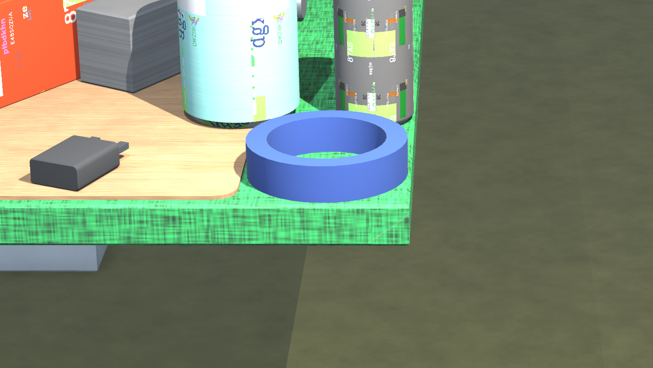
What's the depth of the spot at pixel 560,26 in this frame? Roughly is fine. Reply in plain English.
It's roughly 471 cm from the lens.
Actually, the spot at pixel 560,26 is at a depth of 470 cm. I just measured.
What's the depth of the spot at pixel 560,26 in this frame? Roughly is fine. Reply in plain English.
It's 470 cm away.
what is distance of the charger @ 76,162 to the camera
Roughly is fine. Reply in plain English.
It's 131 cm away.
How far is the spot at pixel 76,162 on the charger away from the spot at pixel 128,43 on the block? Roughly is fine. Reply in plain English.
Straight line: 18 cm.
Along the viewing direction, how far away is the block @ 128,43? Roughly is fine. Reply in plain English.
The depth is 147 cm.
